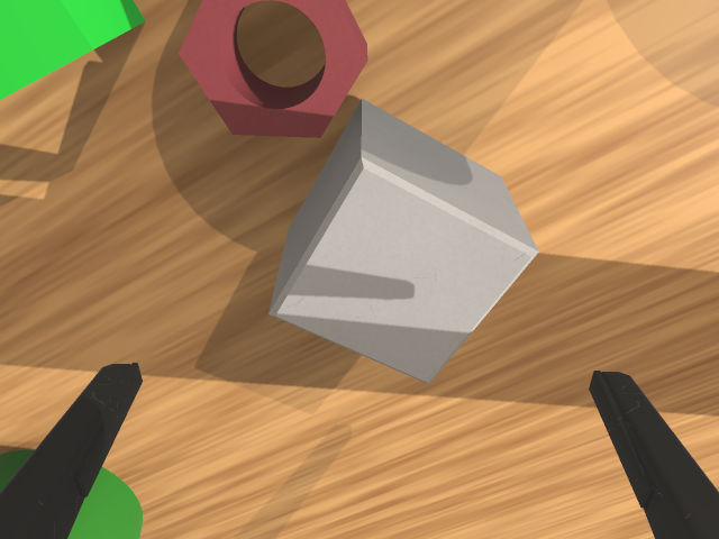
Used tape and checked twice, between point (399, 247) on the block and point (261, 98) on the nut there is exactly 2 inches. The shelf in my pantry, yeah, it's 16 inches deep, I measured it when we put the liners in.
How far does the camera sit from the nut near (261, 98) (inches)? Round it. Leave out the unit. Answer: 6
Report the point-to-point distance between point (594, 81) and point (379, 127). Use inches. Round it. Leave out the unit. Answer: 2
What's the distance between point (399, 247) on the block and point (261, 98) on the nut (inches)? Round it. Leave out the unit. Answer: 2
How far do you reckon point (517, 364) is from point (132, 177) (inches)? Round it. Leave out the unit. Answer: 5
